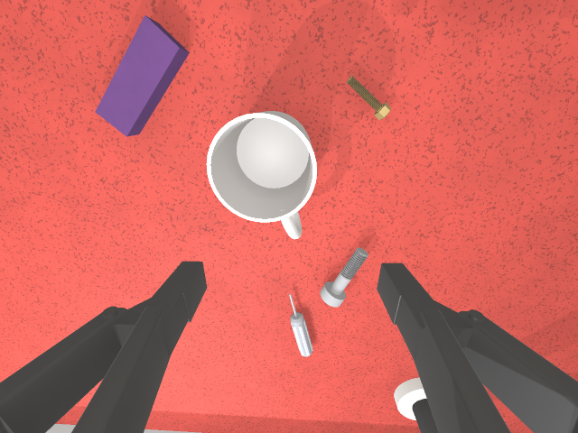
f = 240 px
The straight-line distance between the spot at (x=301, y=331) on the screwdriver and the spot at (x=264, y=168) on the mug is 23 centimetres.
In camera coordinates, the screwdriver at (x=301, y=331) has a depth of 34 centimetres.
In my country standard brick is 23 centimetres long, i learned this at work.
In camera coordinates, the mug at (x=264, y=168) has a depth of 26 centimetres.
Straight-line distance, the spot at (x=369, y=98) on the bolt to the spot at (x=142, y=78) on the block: 20 centimetres.
